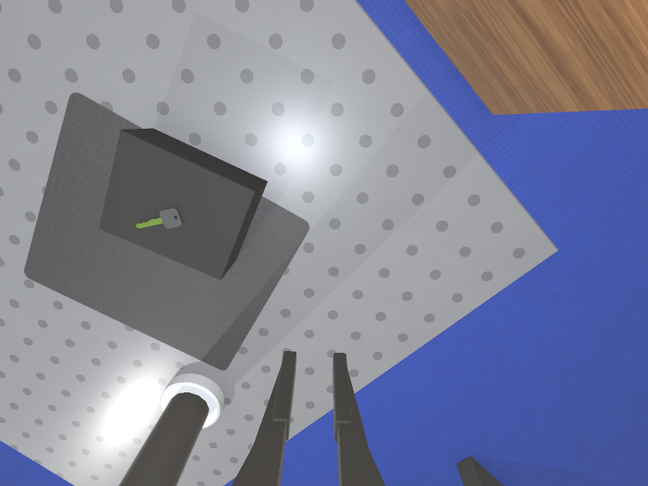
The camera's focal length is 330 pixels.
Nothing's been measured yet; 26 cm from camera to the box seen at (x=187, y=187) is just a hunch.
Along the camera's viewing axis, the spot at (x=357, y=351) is 46 cm out.
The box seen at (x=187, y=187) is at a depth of 33 cm.
